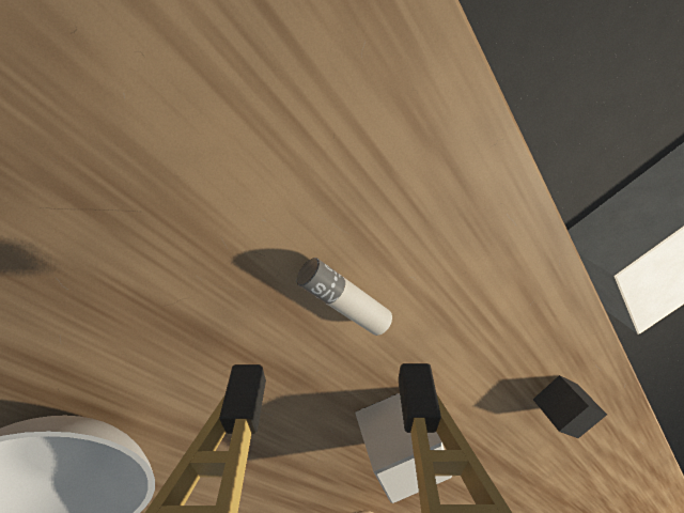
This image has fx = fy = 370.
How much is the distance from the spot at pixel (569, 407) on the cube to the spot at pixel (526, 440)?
6.9 centimetres
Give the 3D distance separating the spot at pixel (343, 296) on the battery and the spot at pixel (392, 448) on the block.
9.8 centimetres
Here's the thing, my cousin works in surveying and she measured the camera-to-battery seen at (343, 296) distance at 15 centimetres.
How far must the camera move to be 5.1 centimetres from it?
9.9 centimetres
